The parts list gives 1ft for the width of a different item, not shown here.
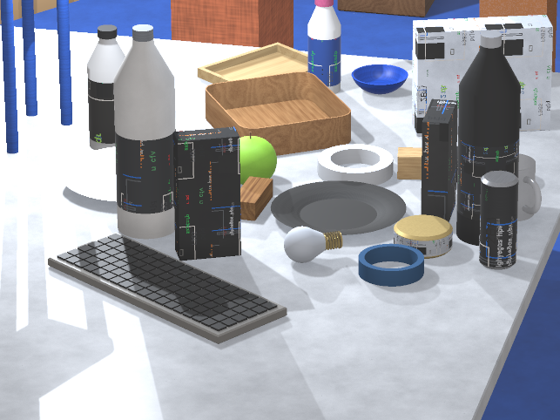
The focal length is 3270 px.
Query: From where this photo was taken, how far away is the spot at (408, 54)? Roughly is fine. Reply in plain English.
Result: Depth: 24ft.
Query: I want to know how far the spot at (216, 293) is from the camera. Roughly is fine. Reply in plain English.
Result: 15ft, roughly.
